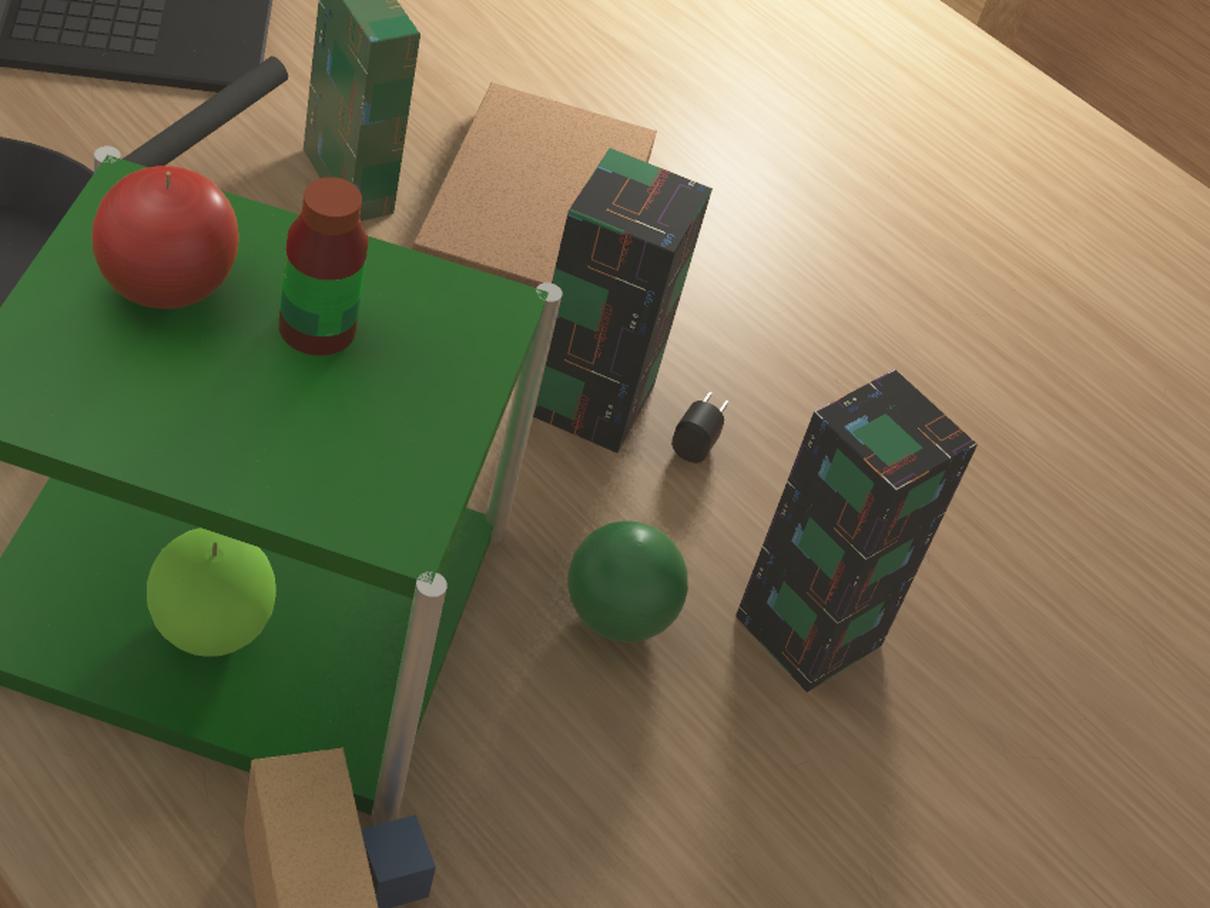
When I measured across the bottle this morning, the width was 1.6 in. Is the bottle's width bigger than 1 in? Yep.
